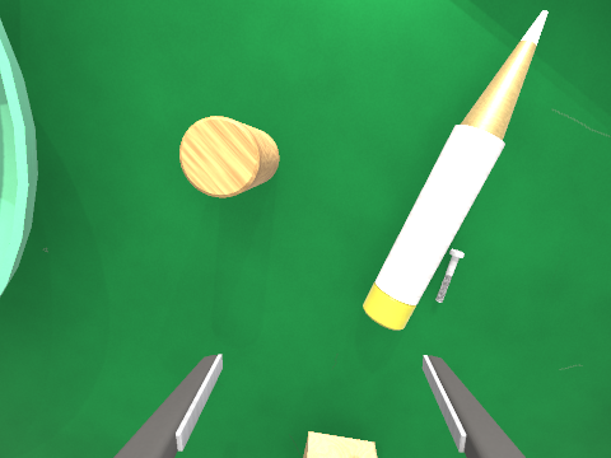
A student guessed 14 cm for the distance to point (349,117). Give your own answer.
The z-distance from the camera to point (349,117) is 13 cm.
